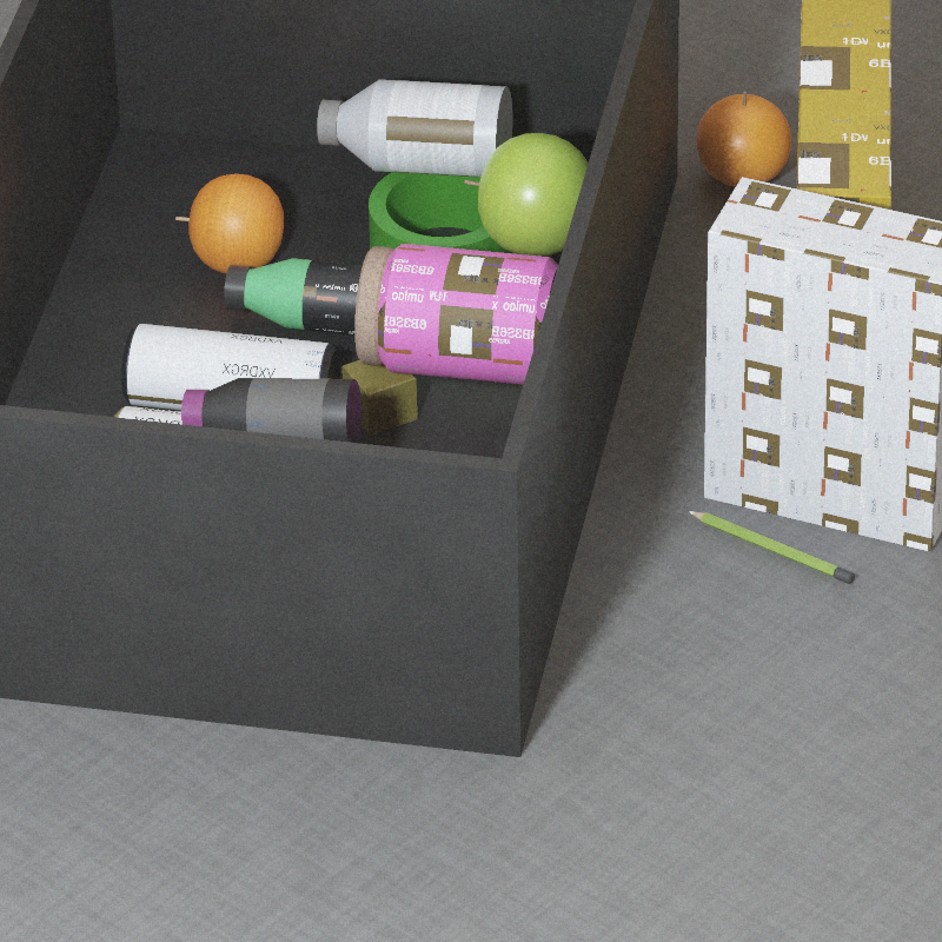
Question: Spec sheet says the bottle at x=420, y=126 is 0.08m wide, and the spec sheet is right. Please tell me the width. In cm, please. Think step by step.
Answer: True size ≈ 8.0 cm (as stated)
There's nothing to calculate: the width is 8.0 cm.
